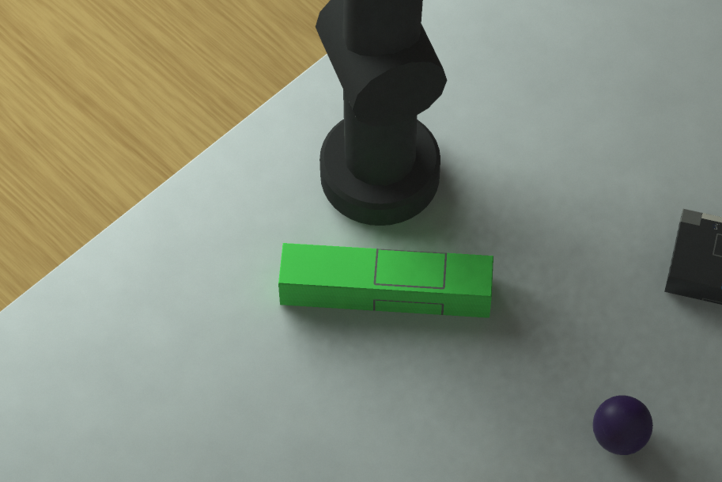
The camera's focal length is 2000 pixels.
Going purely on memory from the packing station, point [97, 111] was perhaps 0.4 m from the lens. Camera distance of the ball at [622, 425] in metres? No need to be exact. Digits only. 1.7
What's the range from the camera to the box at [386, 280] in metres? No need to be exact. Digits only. 1.7
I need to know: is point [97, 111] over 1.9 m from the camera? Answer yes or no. yes
